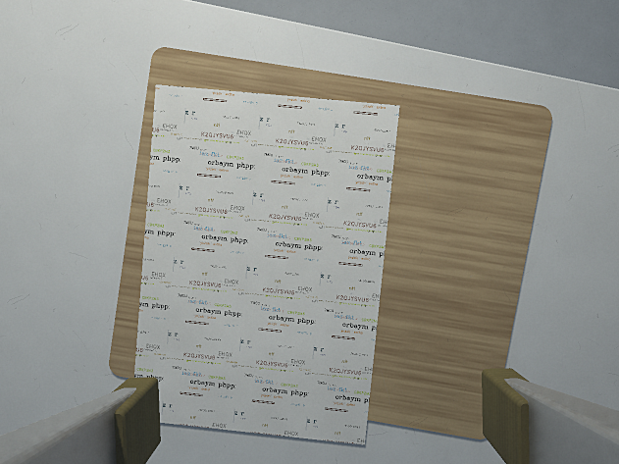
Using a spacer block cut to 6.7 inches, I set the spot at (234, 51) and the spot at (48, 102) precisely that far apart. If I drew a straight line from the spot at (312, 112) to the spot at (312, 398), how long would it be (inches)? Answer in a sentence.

The straight-line distance between the spot at (312, 112) and the spot at (312, 398) is 9.8 inches.

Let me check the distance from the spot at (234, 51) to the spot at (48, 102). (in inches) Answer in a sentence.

The vector from the spot at (234, 51) to the spot at (48, 102) has a length of 6.7 inches.

